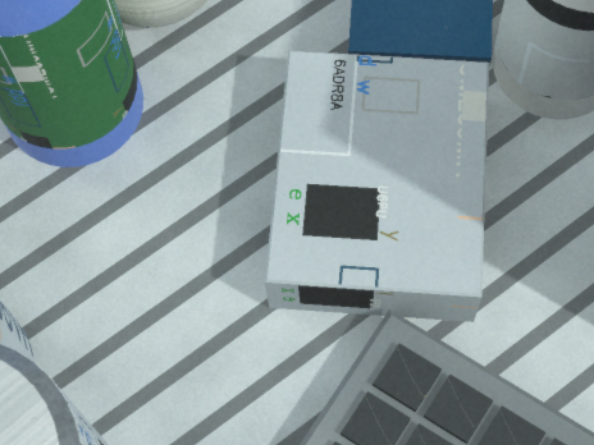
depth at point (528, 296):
16 inches
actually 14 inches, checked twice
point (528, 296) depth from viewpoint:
14 inches
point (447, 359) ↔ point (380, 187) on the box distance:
2 inches
